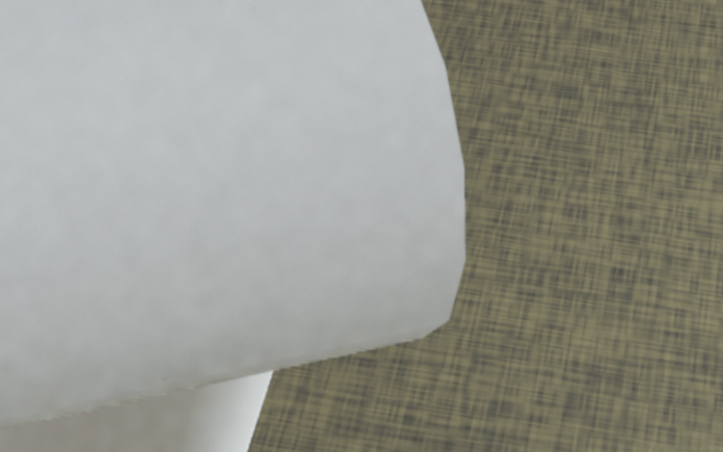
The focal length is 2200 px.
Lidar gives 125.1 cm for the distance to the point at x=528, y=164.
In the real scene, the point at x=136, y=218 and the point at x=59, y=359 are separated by 3.5 cm, point to point.
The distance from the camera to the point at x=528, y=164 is 125.1 cm.
